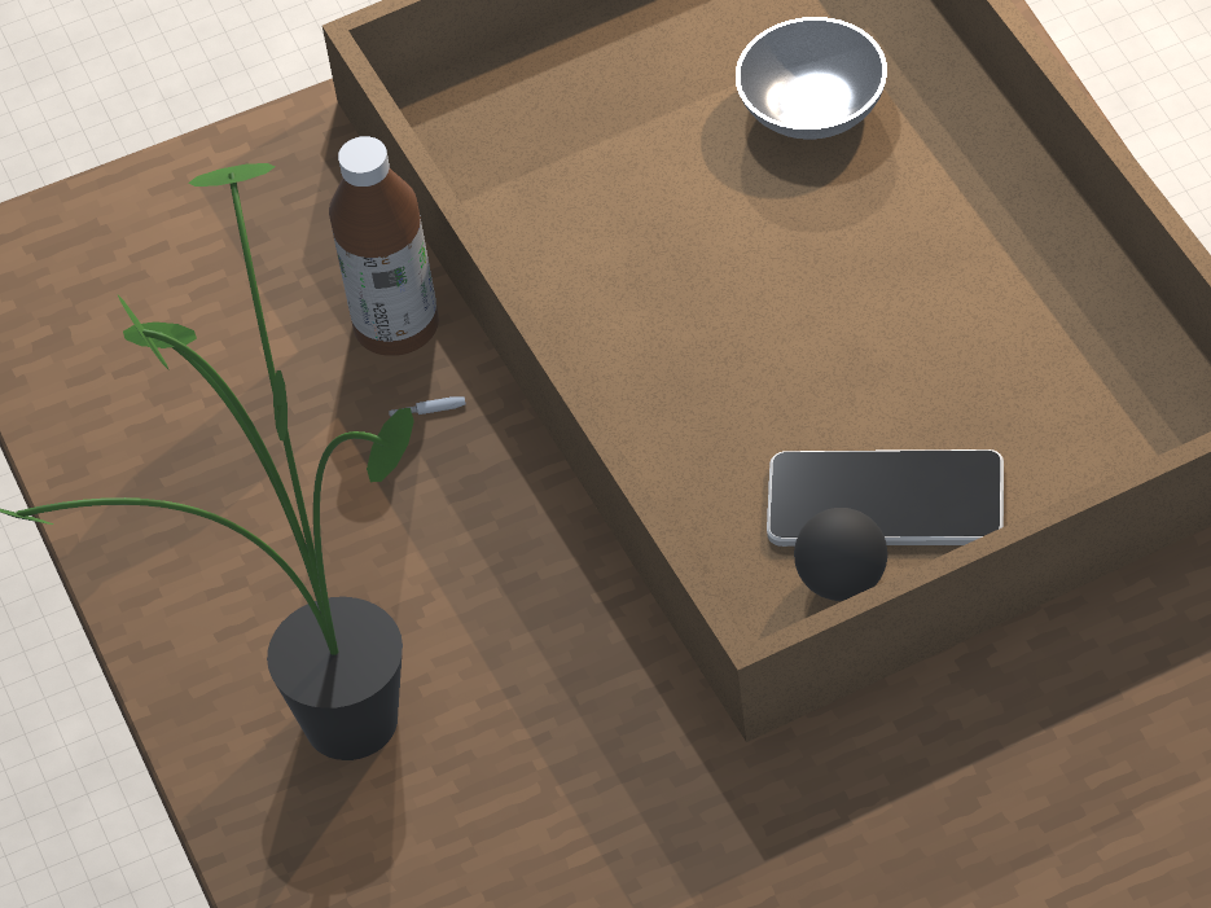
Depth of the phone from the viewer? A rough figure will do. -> 285 cm
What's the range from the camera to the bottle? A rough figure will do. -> 288 cm
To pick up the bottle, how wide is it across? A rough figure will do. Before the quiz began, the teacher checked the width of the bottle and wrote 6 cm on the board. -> 6 cm
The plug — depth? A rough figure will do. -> 313 cm
